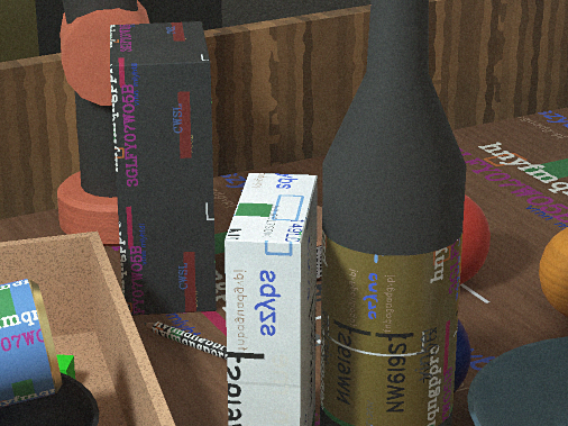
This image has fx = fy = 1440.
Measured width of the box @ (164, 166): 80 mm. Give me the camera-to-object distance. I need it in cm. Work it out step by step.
Actual span = 8.0 cm (as stated)
Edge pixels: (116, 170), (213, 166)
Span in the image = sqrt((213 - 116)^2 + (170 - 166)^2) = 97 px
Depth = focal length * actual span / span in the image = 1440 * 8.0 / 97 = 118.8 cm
